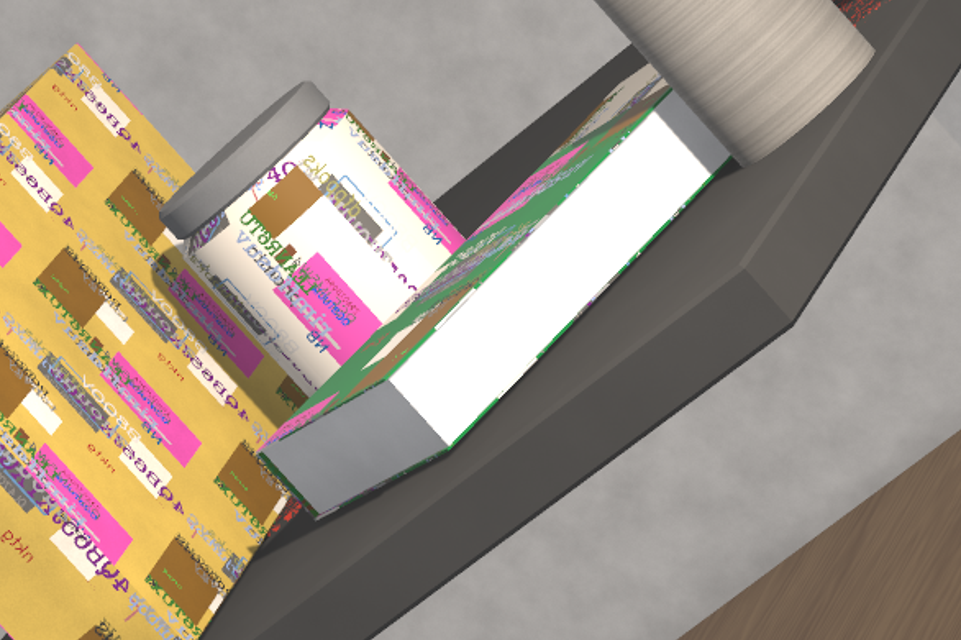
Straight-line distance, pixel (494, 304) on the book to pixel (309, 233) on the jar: 0.5 ft.
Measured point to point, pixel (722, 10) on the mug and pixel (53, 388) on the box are 1 ft apart.
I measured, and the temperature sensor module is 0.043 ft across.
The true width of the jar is 0.3 ft.
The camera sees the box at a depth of 6.4 ft.
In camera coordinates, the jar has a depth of 6.6 ft.
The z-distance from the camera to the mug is 6.1 ft.
